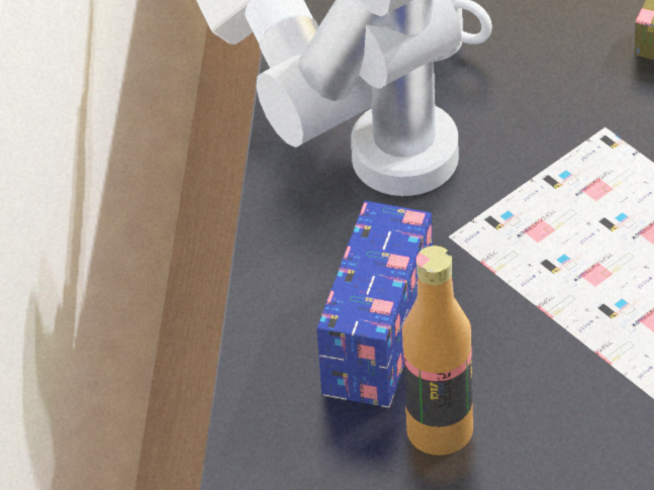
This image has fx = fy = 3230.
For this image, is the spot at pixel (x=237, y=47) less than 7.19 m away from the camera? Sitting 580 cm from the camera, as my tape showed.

yes

